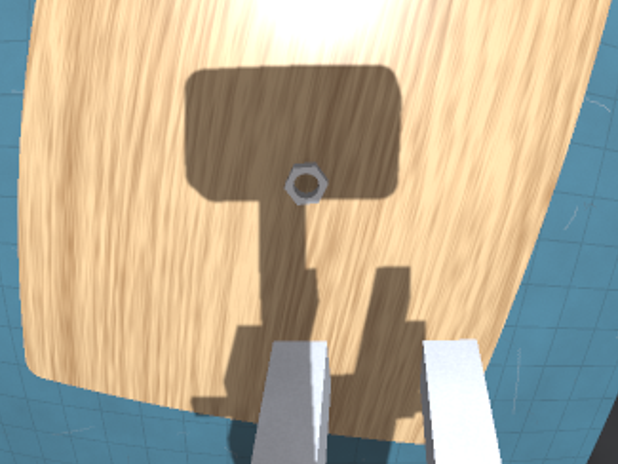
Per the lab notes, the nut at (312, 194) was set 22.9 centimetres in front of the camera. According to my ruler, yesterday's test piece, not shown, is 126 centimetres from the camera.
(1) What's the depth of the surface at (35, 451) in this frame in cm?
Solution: The depth is 29.6 centimetres.
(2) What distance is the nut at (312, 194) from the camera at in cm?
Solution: 22.9 centimetres, as you mentioned.
